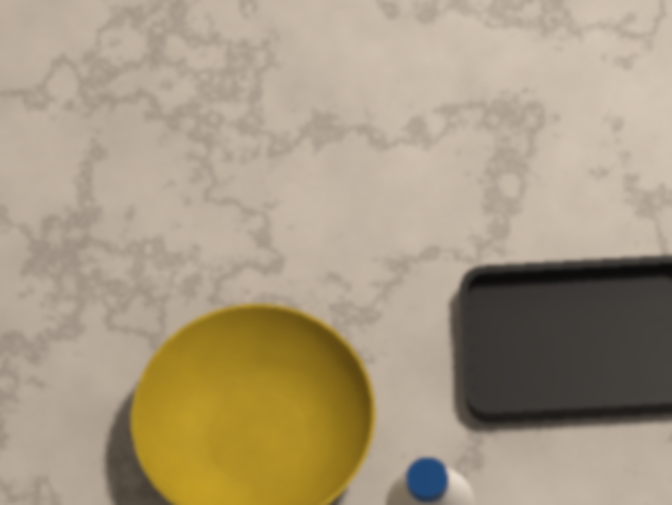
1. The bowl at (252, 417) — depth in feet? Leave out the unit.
10.2
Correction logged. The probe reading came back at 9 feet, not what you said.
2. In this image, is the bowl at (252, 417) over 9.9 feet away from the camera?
No
